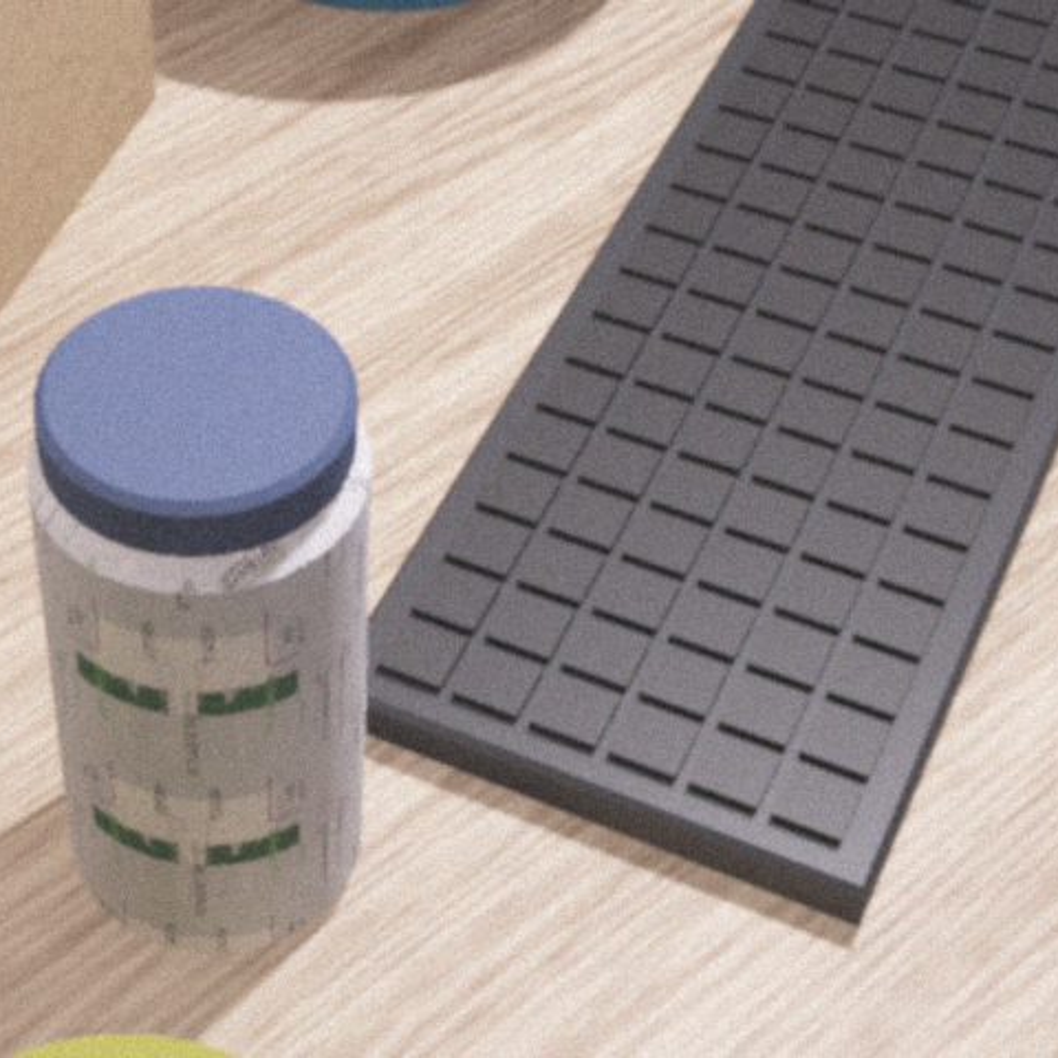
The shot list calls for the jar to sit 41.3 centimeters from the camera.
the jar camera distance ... 46.2 centimeters
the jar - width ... 6.3 centimeters
